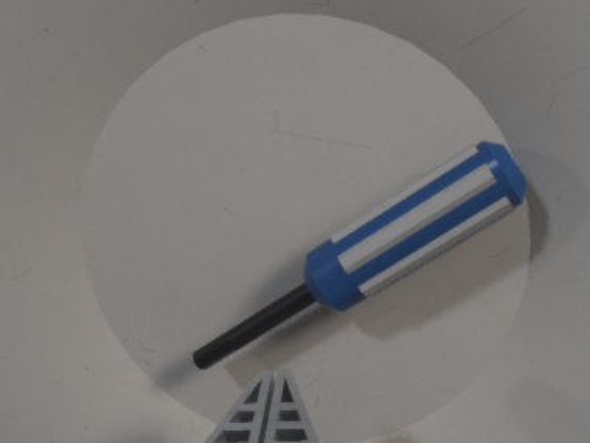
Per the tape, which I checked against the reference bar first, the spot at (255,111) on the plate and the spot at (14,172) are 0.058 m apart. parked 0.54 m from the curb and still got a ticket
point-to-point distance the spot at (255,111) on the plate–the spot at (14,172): 0.058 m
